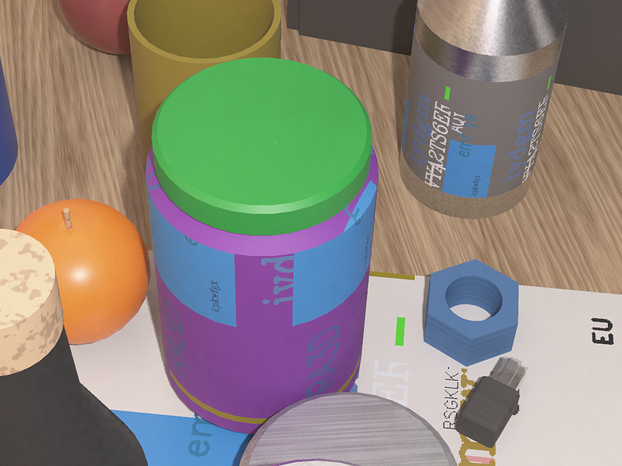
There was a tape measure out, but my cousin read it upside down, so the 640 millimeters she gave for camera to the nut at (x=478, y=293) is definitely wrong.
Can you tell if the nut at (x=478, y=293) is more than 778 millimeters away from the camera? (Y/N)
N
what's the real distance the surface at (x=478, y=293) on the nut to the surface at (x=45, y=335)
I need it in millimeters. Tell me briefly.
Looks like 311 millimeters.
